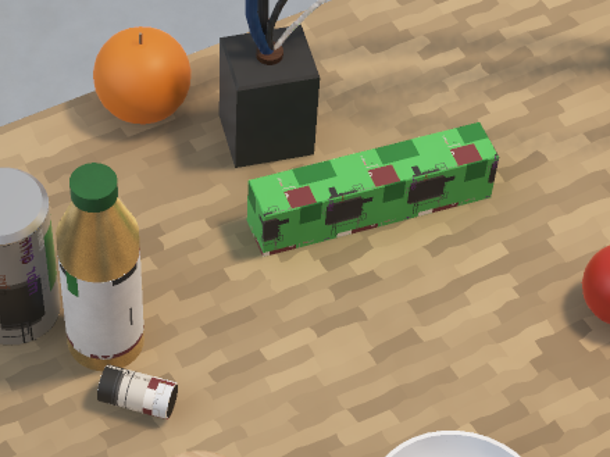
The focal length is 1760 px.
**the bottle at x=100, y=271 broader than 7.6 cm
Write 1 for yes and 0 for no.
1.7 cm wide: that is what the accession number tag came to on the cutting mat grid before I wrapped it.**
0

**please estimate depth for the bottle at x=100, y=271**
Roughly 112.9 cm

